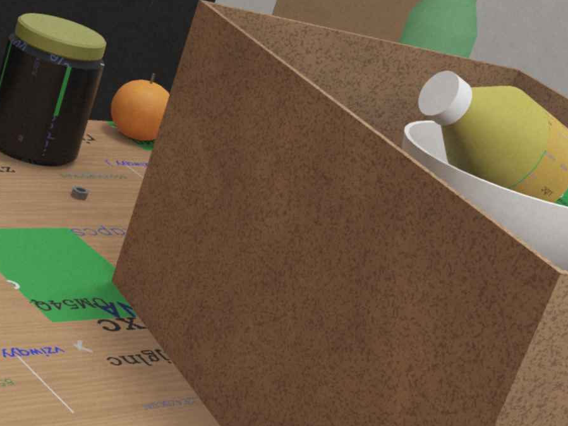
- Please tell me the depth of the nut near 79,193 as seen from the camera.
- 110.1cm
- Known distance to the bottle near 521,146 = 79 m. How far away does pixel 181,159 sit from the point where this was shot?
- 90.4cm
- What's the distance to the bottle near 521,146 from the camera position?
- That 79 m doesn't fit this picture. I'd estimate 79.1cm.
